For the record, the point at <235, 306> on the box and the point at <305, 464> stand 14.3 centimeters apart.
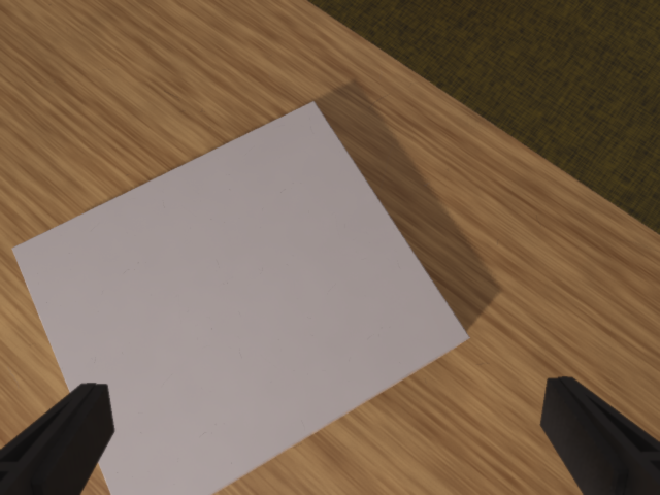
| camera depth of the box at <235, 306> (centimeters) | 39.2 |
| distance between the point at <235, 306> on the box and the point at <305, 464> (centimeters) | 14.3 |
